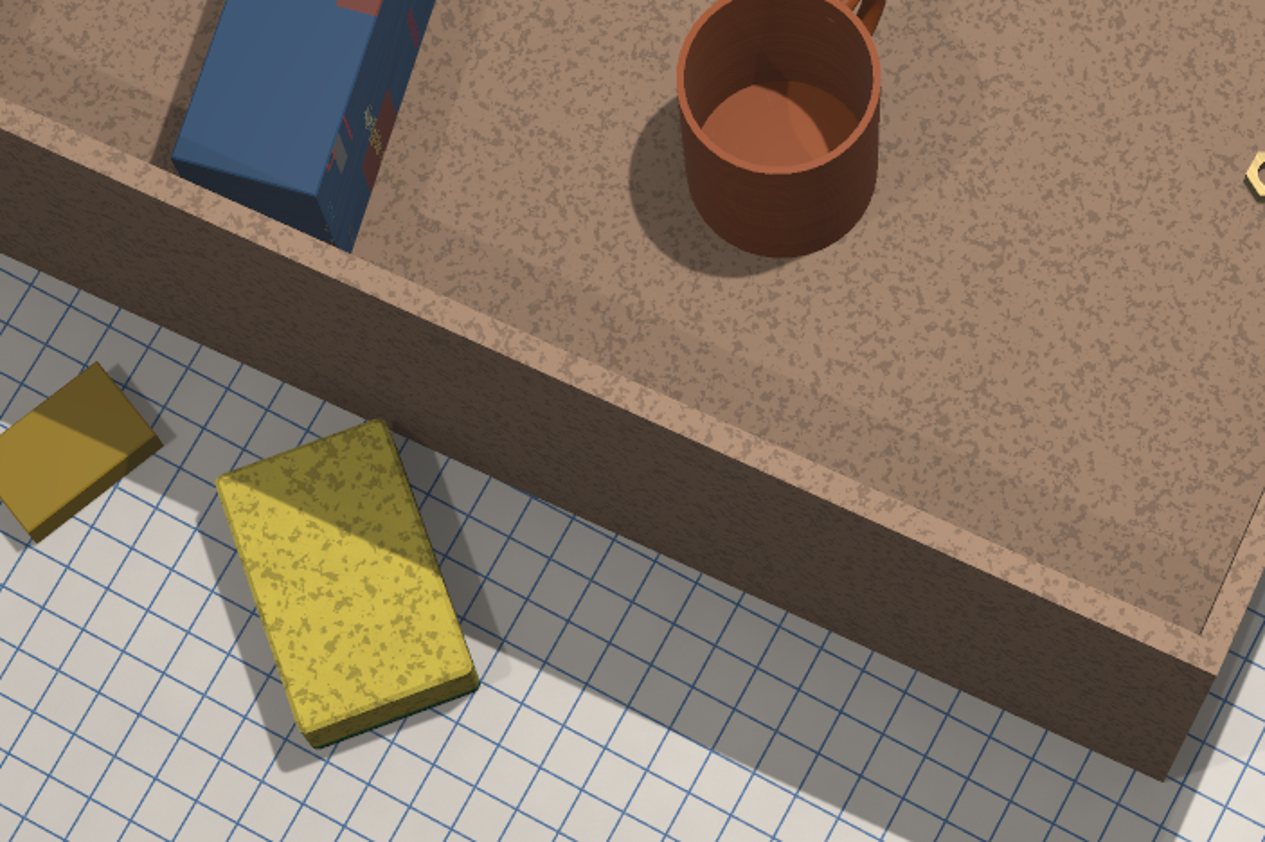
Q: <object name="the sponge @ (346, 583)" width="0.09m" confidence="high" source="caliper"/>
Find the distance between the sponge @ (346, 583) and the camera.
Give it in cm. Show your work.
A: True size ~ 9.0 cm (as stated)
Edge pixels: (259, 615), (434, 553)
Size in the image = sqrt((434 - 259)**2 + (615 - 553)**2) = 186 px
Focal length ~ 3730 px
Depth = focal length * true size / size in the image = 3730 * 9.0 / 186 = 180.5 cm
